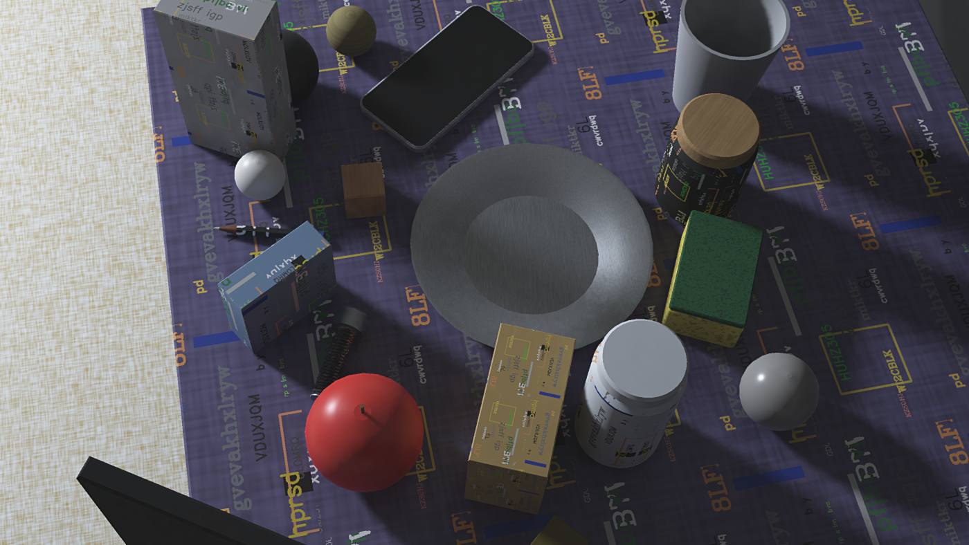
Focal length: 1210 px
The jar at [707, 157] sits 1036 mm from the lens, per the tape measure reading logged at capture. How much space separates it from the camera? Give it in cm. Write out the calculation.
Distance from the camera ≈ 103.6 cm, as given
No estimate is needed, so the answer is 103.6 cm.
